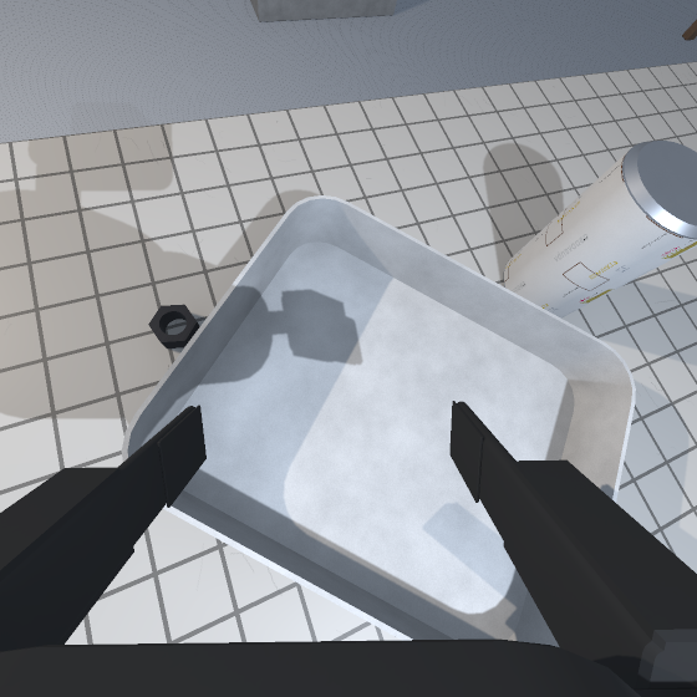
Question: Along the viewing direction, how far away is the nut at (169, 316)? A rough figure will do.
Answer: The camera is separated from the nut at (169, 316) by 24 cm.

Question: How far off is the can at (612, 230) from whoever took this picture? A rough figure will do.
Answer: The can at (612, 230) is at a depth of 20 cm.

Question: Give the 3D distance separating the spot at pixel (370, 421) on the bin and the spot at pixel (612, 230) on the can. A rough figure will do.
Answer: A string stretched from the spot at pixel (370, 421) on the bin to the spot at pixel (612, 230) on the can would measure 18 cm.

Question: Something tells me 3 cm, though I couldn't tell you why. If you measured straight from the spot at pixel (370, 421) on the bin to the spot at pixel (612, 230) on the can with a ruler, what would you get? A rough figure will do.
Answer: A straight line from the spot at pixel (370, 421) on the bin to the spot at pixel (612, 230) on the can would be 18 cm long.

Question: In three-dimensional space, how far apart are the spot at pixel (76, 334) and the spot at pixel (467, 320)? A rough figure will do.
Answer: Between the spot at pixel (76, 334) and the spot at pixel (467, 320), the distance is 28 cm.

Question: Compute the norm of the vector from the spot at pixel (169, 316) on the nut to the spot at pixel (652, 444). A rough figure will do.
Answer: As the crow flies, the spot at pixel (169, 316) on the nut to the spot at pixel (652, 444) is 37 cm.

